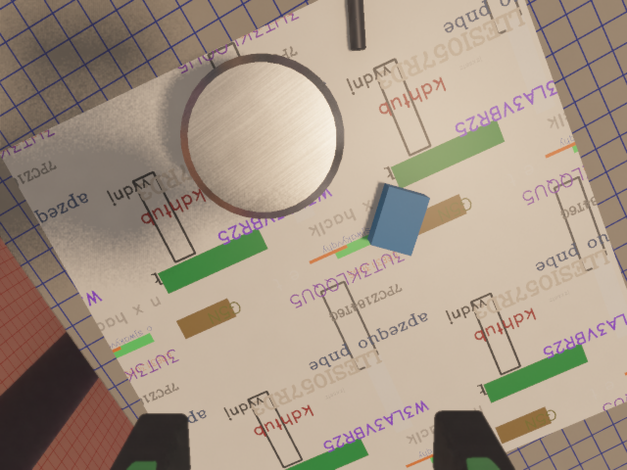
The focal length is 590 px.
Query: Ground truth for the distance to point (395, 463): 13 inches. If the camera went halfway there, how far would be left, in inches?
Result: 6.5
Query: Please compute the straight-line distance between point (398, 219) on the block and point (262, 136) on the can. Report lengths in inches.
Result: 4.1
